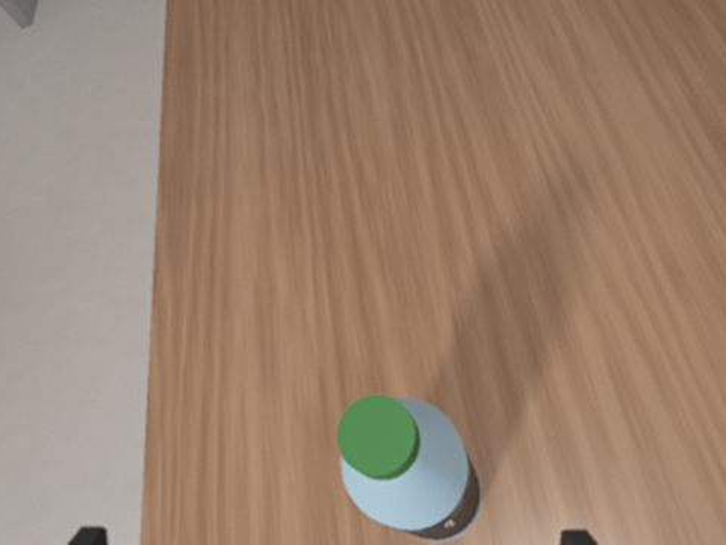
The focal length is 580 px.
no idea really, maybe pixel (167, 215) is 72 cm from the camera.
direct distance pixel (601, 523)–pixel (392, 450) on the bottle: 20 cm.
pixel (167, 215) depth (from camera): 53 cm.
